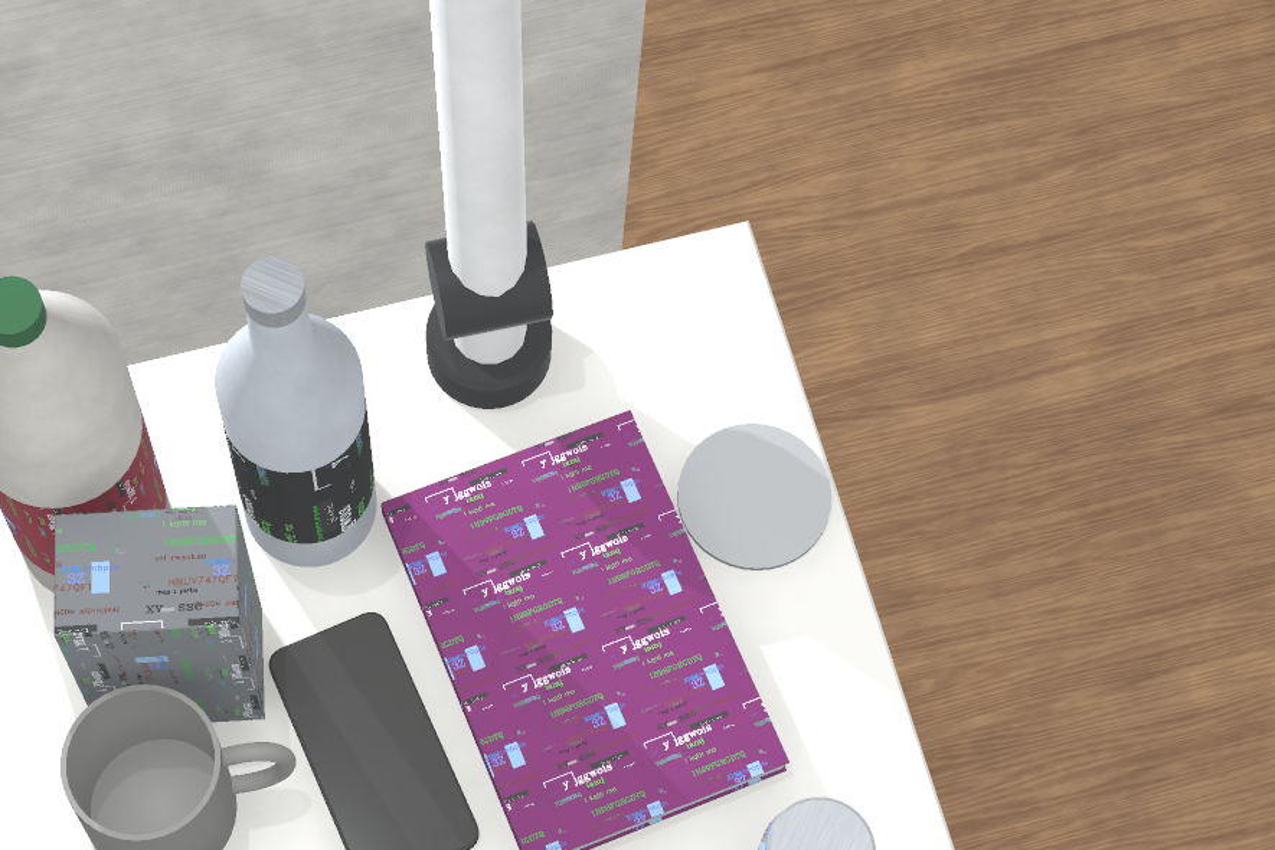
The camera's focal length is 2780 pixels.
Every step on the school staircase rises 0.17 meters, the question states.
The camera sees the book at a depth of 1.55 meters.
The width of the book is 0.16 meters.
